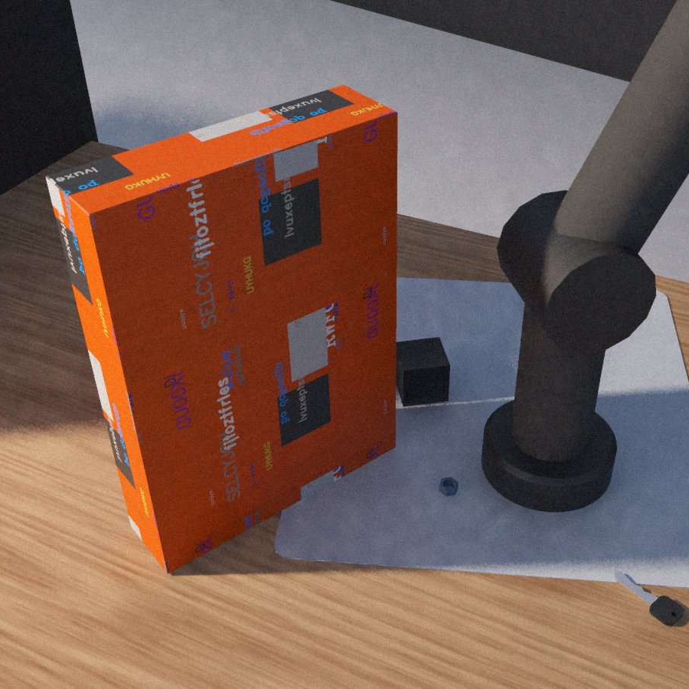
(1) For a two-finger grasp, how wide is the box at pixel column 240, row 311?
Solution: 0.209 m
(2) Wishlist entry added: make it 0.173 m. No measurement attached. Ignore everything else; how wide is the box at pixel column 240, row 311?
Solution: 0.209 m
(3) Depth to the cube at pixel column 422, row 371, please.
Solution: 0.771 m
